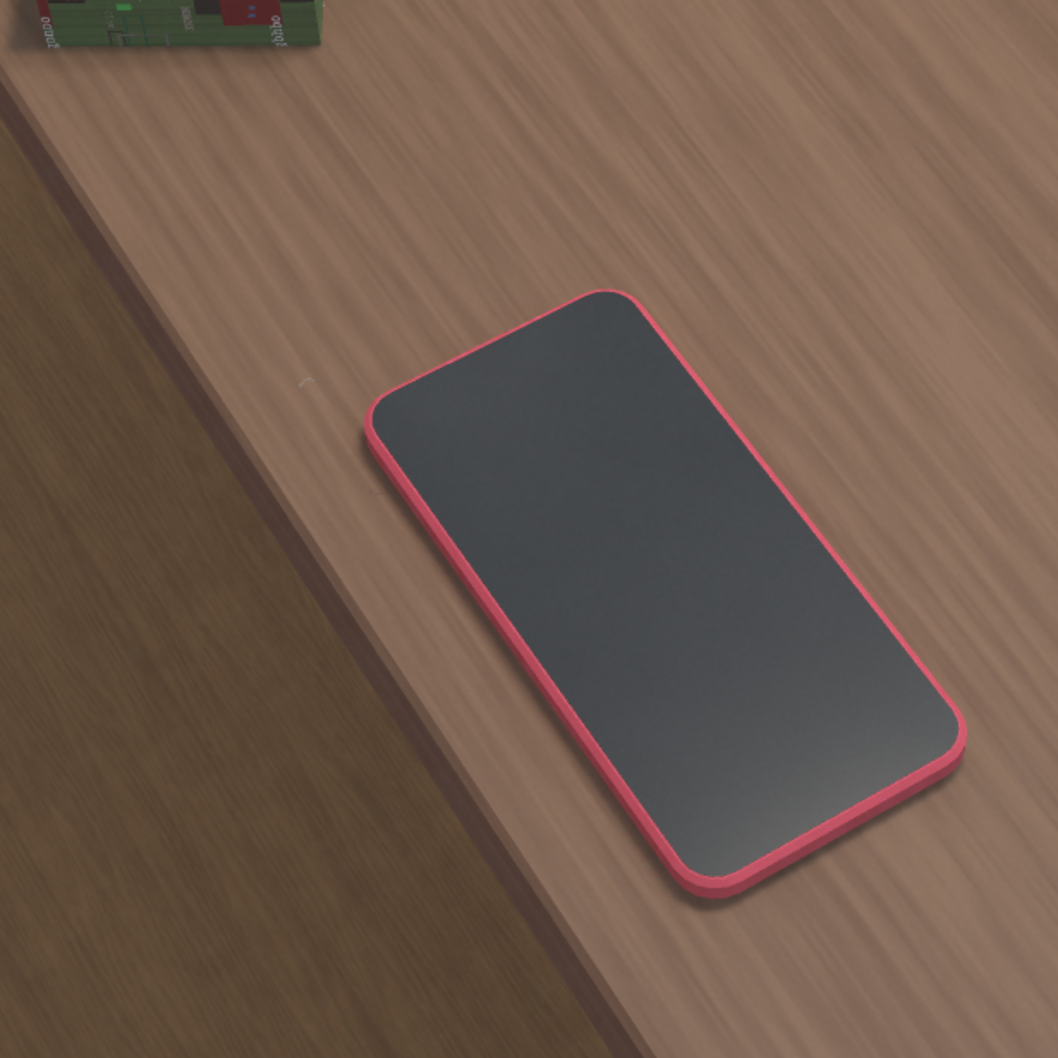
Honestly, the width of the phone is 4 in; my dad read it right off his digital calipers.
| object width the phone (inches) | 4 |
